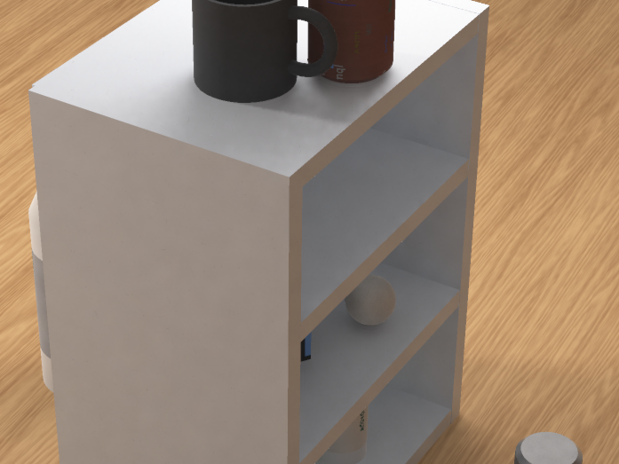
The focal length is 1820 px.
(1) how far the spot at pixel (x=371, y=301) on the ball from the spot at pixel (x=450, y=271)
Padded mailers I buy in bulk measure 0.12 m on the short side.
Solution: About 0.1 m.
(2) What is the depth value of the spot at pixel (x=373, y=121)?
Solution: About 1.32 m.
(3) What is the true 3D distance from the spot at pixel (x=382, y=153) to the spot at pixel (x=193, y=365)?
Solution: About 0.26 m.
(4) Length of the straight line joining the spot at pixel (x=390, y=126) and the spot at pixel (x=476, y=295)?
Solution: About 0.35 m.
